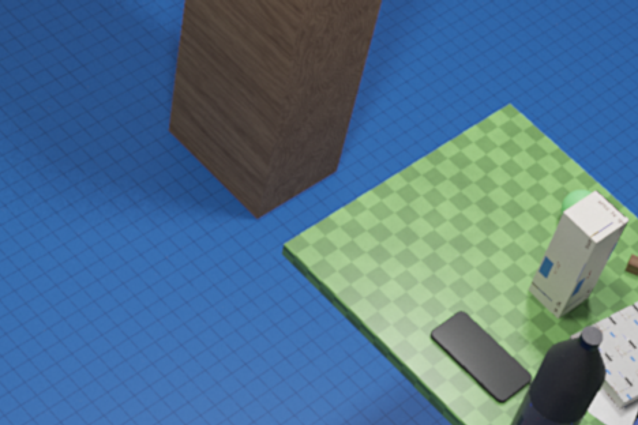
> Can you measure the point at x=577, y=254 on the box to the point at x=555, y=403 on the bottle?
about 0.31 m
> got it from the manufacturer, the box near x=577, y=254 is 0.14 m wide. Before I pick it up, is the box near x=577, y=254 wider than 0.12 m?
yep
